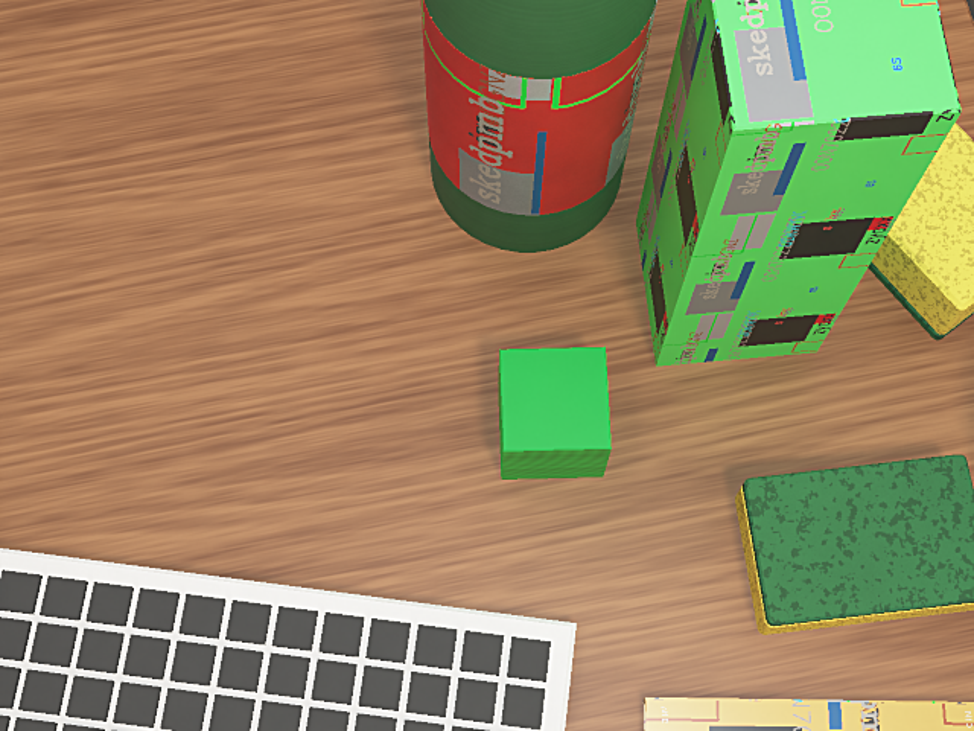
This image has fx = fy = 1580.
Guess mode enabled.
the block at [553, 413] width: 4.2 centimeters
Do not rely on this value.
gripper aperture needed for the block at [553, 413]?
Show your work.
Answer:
Depth ~ 63.9 cm
Endpoints: (500, 414), (608, 411)
Size in pixels = sqrt((608 - 500)**2 + (414 - 411)**2) = 108 px
True size = depth * size in pixels / focal length = 63.9 * 108 / 1580 = 4.4 cm
